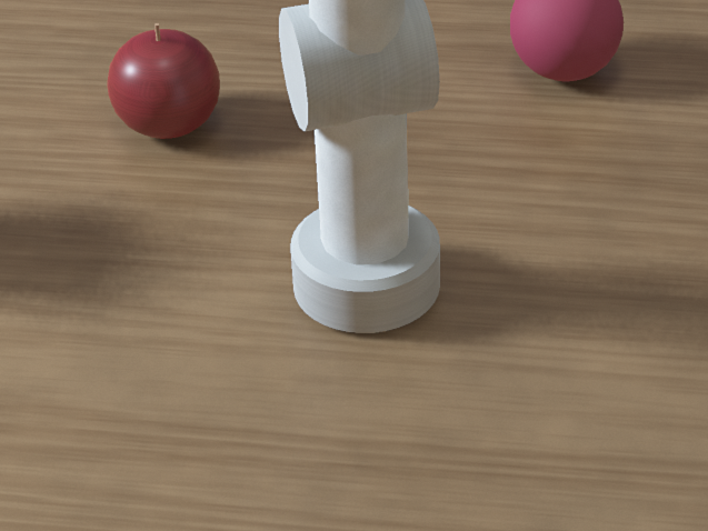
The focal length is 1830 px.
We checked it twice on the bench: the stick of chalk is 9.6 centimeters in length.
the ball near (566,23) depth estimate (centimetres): 103.6
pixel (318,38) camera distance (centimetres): 82.2
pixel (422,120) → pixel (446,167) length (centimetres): 4.7
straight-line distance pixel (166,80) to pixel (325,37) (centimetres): 20.9
